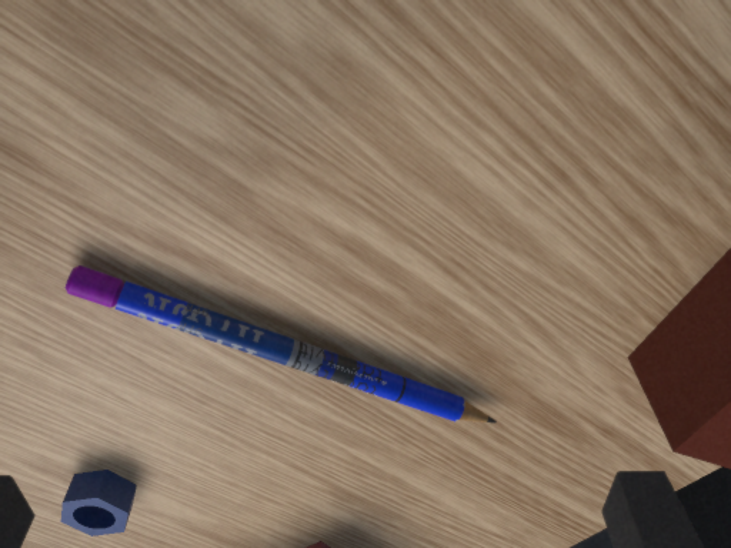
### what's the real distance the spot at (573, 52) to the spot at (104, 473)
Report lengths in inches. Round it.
7

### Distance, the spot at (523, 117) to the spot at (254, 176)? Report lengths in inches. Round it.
2

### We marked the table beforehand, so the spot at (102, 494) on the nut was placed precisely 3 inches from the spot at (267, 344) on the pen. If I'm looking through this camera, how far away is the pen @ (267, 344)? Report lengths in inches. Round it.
6

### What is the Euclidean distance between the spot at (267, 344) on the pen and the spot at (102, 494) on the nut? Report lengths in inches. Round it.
3

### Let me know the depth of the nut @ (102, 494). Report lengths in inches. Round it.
7

